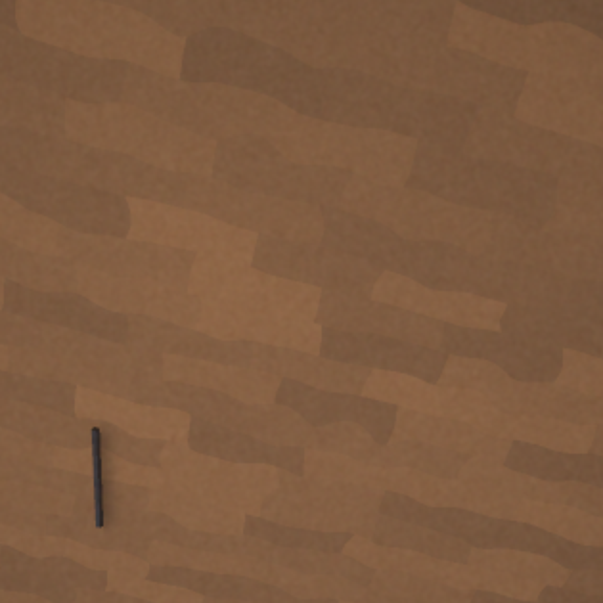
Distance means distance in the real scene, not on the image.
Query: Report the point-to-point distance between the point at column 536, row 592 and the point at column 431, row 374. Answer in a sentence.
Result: The distance is about 107 millimeters.
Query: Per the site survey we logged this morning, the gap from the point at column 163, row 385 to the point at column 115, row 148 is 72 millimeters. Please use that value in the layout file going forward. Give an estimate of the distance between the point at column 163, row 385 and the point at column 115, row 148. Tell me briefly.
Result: Straight line: 72 millimeters.
